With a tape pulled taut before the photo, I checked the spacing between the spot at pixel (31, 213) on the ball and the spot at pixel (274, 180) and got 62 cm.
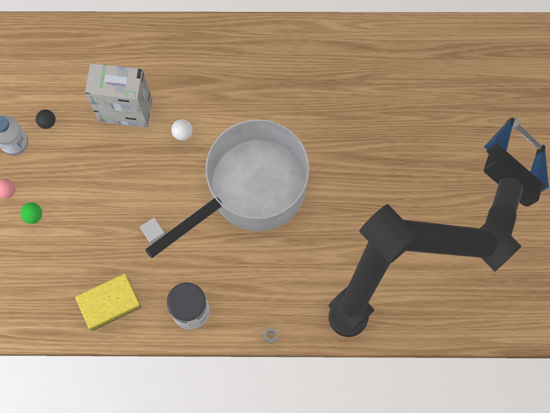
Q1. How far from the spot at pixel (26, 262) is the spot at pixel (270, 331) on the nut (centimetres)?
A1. 64

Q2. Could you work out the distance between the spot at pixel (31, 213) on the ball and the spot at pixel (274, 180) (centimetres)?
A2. 62

